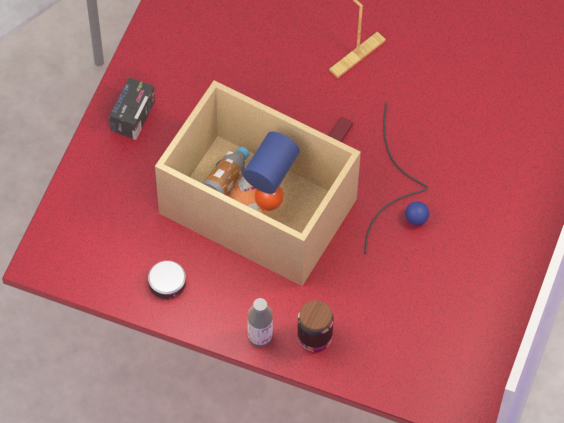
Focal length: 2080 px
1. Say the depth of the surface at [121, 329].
Approximately 18.3ft
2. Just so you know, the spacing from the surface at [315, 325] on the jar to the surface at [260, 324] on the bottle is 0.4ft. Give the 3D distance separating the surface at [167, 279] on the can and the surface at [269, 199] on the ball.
Approximately 1ft
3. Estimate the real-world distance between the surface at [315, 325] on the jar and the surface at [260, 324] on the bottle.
0.4ft
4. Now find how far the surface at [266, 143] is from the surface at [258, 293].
Approximately 1.1ft
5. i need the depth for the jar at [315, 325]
Approximately 15ft
